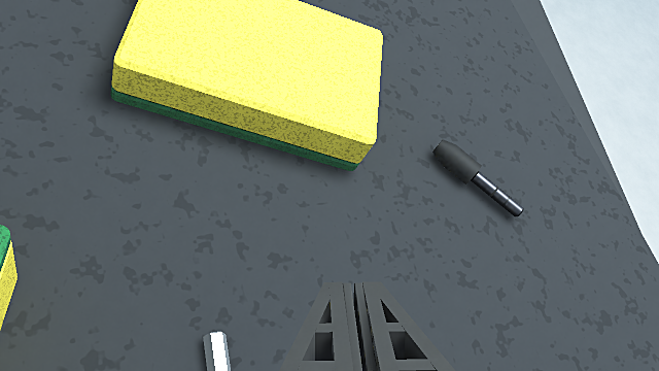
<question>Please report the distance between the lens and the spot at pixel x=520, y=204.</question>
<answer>Approximately 312mm</answer>
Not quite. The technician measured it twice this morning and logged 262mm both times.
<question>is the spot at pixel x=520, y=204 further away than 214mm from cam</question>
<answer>Yes</answer>
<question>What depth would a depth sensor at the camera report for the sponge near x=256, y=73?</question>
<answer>Approximately 218mm</answer>
